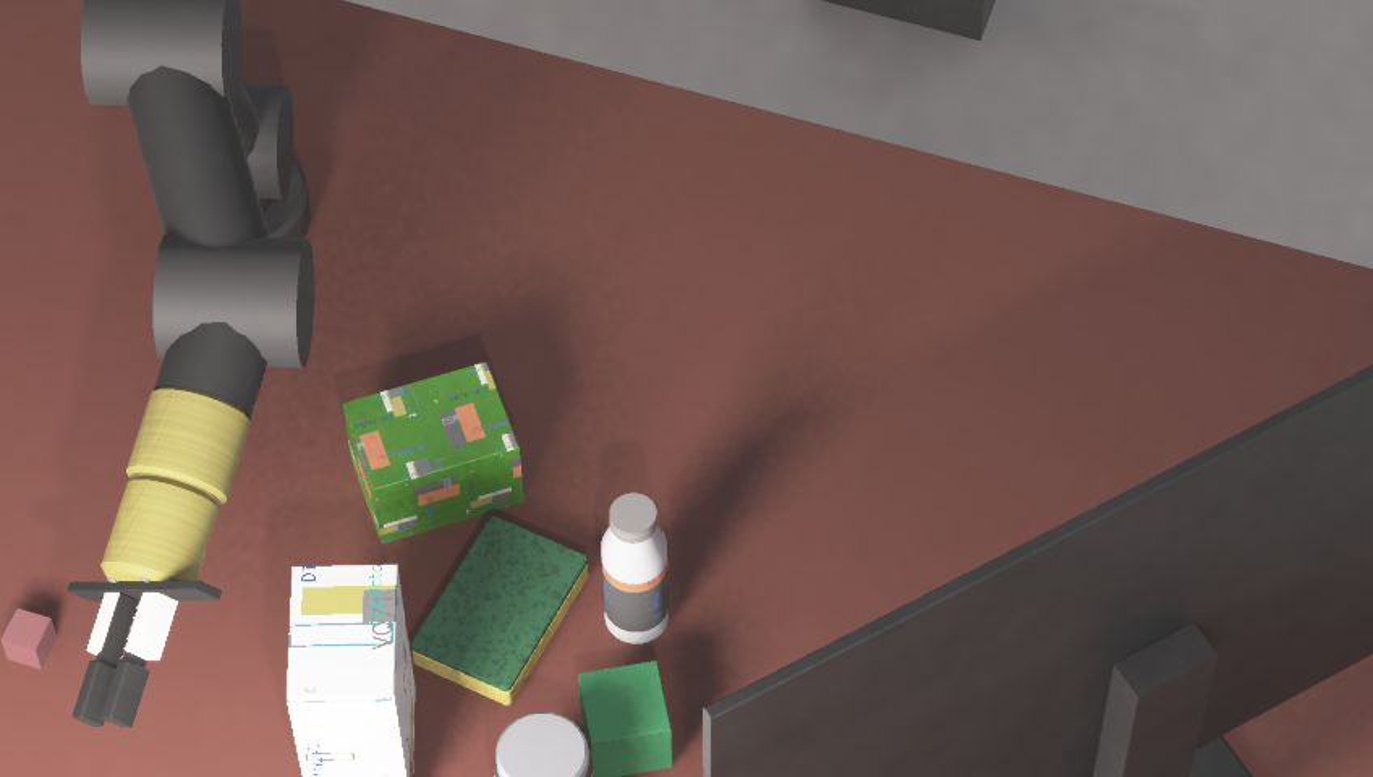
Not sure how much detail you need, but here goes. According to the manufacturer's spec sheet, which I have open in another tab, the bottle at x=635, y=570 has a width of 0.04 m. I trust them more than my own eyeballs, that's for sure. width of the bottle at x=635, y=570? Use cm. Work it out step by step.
Actual size = 4.0 cm (your figure)
No estimate is needed, so the answer is 4.0 cm.
